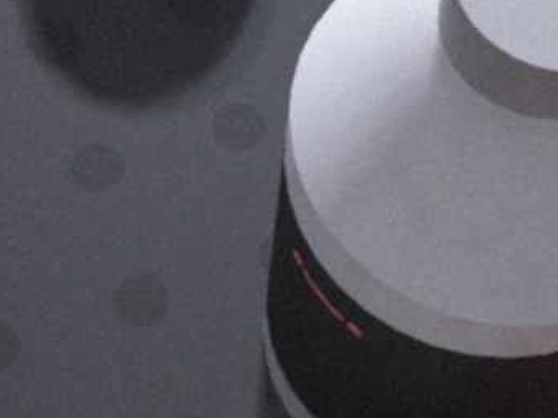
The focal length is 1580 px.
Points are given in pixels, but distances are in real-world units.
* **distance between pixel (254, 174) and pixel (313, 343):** 8 cm
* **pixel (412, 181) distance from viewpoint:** 23 cm
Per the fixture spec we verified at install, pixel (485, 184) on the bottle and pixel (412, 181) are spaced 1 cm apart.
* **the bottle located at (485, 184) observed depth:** 20 cm
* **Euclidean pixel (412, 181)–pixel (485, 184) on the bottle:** 1 cm
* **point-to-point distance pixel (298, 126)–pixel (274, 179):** 10 cm
